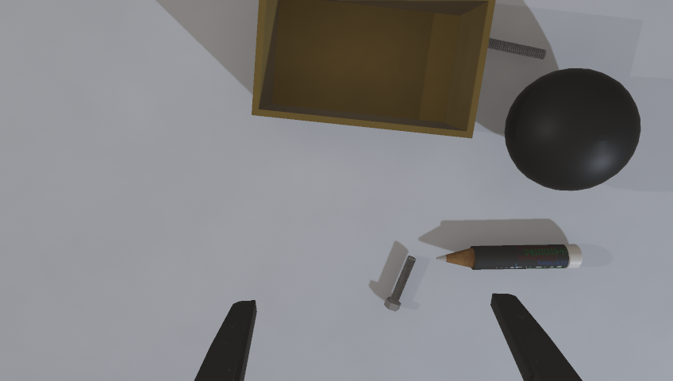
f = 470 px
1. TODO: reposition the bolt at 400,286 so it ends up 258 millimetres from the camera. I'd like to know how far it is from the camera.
311 millimetres
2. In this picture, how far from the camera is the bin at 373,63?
283 millimetres
